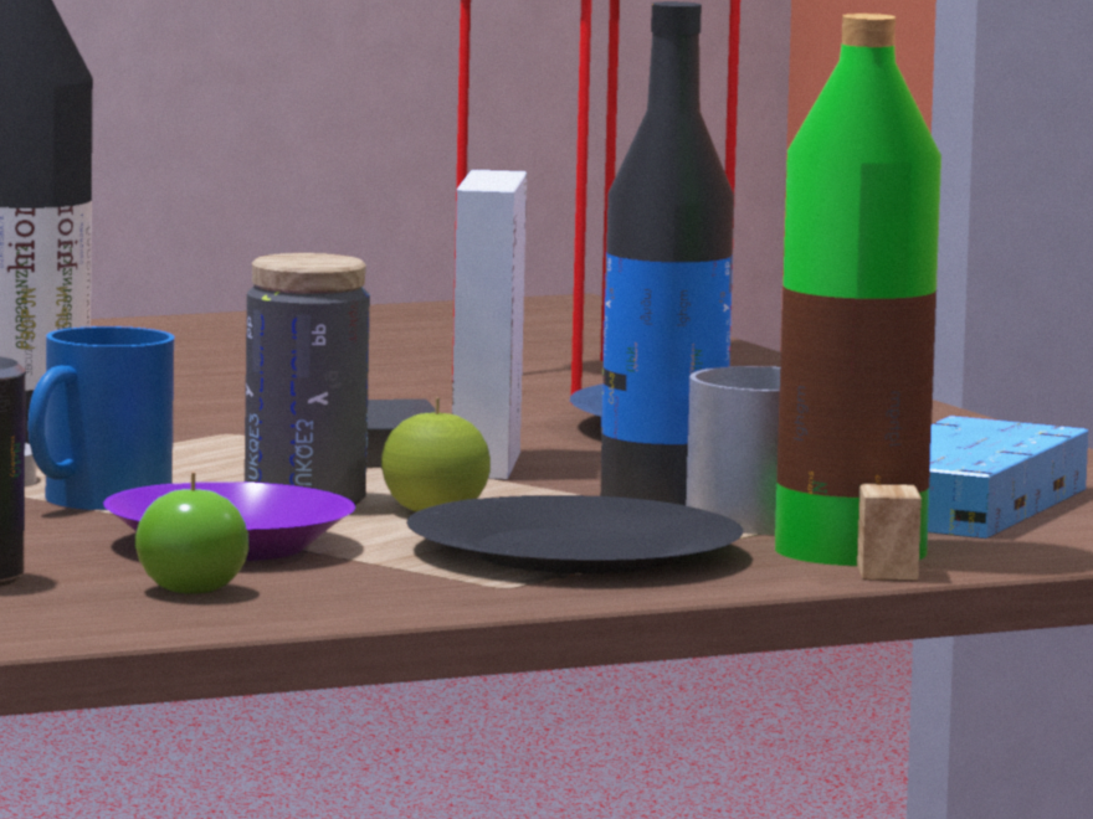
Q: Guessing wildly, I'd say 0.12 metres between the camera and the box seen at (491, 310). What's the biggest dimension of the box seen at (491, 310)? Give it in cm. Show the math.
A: Depth ≈ 332.7 cm
Opposite edges: (485, 442), (492, 171)
Span in the image = √((492 - 485)² + (442 - 171)²) = 271 px
Focal length ≈ 5390 px
Real span = depth · span in the image / focal length = 332.7 · 271 / 5390 = 16.7 cm
